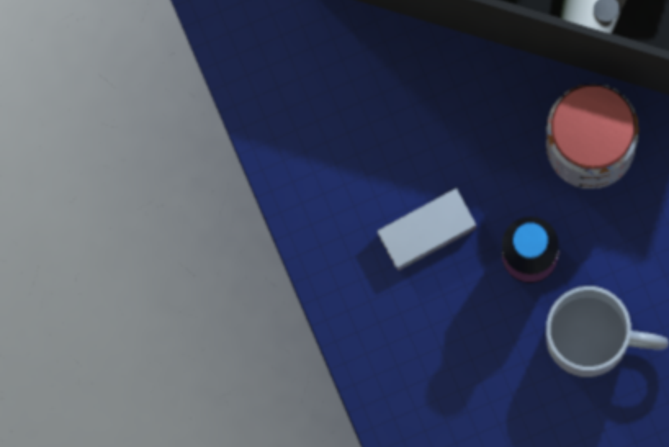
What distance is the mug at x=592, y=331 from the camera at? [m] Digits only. 4
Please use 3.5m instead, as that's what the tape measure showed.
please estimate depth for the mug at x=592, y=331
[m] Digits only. 3.5
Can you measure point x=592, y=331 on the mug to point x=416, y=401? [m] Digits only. 0.15
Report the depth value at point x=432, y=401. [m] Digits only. 3.5
